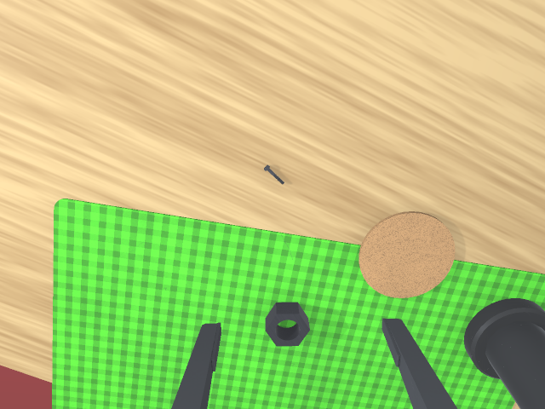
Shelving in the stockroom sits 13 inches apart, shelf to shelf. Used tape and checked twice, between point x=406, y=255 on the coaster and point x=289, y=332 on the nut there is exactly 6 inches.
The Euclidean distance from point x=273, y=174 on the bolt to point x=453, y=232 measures 8 inches.
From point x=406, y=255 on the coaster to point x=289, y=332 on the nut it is 6 inches.
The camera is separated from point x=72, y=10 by 15 inches.
